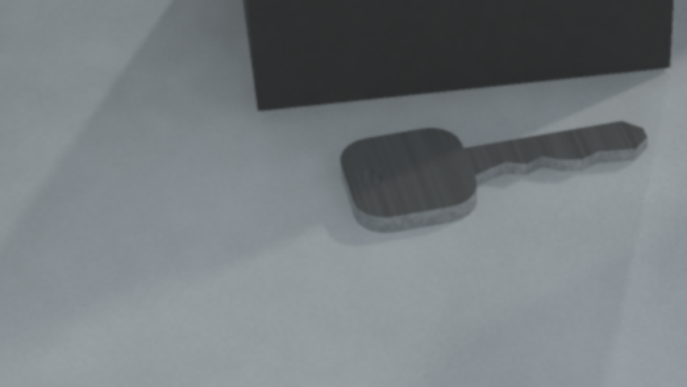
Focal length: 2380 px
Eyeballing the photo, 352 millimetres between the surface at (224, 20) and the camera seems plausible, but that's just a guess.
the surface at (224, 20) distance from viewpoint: 449 millimetres
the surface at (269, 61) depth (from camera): 420 millimetres
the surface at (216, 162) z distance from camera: 418 millimetres
